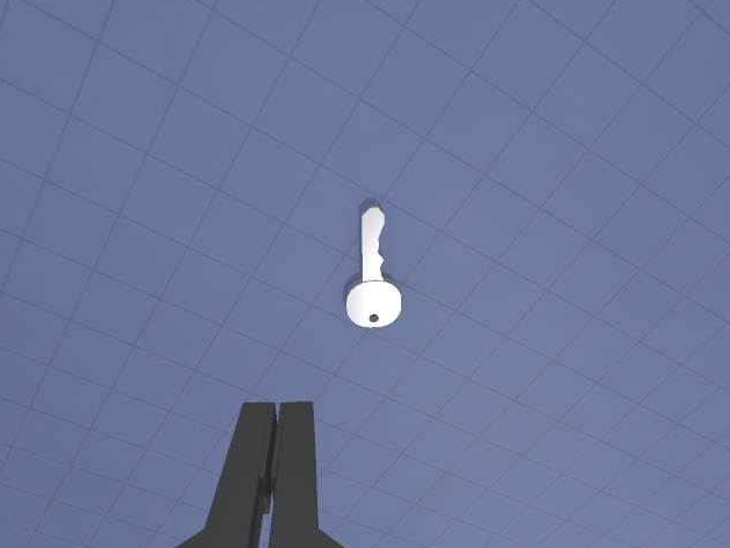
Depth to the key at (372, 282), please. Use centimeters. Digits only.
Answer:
23.3
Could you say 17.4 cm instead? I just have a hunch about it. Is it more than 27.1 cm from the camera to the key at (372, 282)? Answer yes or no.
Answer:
no
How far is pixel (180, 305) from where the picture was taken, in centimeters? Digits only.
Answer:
23.7
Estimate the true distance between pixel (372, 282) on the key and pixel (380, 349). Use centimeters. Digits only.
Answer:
3.6
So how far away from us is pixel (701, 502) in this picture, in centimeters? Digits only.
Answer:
32.3
